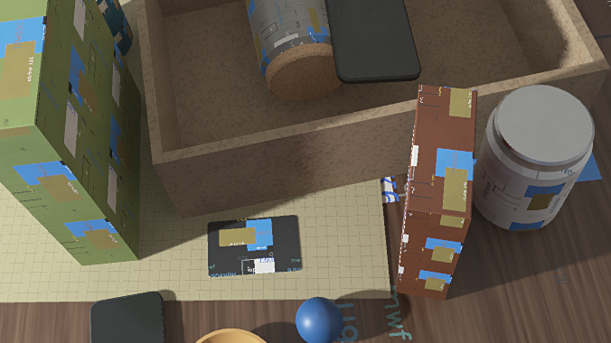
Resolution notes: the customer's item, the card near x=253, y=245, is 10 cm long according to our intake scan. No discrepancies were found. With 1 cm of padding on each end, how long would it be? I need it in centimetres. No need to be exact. 12
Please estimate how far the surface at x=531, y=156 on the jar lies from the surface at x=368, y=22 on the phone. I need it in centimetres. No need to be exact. 25
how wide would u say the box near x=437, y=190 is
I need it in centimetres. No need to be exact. 5
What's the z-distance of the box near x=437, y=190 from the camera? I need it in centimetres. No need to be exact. 57
